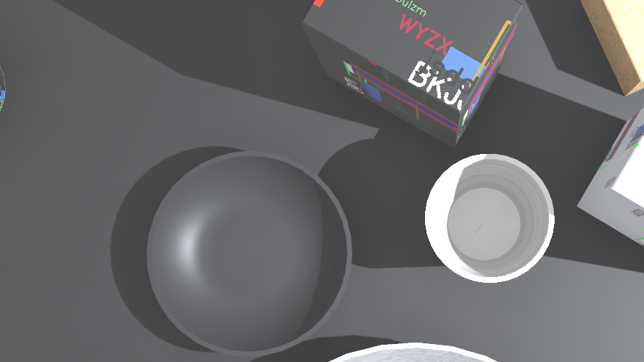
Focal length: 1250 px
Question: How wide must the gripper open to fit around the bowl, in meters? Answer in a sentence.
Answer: Width-wise, the bowl comes in at 0.125 metres.

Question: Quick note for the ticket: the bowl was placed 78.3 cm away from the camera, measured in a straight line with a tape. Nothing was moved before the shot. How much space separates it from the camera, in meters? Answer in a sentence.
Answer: The bowl has a depth from the camera of 0.783 metres.

